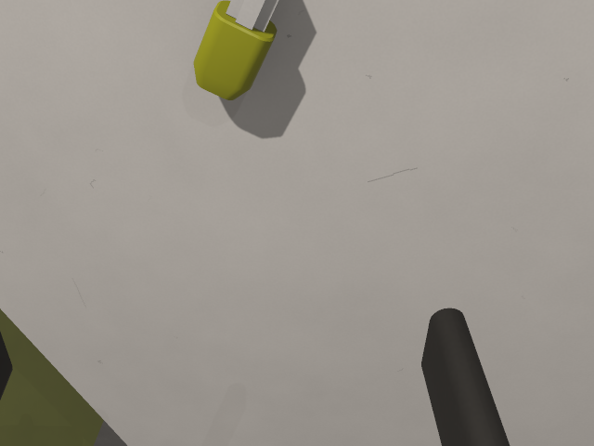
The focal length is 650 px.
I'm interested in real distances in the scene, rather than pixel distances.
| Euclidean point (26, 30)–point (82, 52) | 0.018 meters |
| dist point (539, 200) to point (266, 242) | 0.094 meters |
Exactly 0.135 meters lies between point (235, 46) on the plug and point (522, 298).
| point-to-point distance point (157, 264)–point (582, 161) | 0.149 meters |
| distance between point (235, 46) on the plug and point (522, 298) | 0.135 meters |
